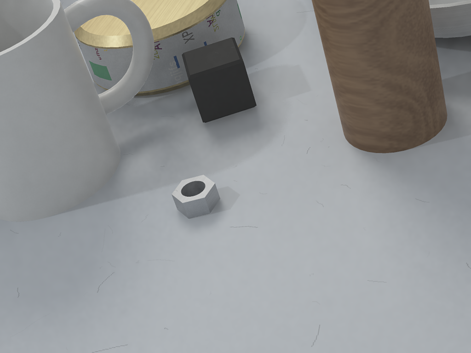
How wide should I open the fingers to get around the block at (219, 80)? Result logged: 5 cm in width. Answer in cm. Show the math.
Real size ≈ 5.0 cm (given)
There's nothing to calculate: the width is 5.0 cm.
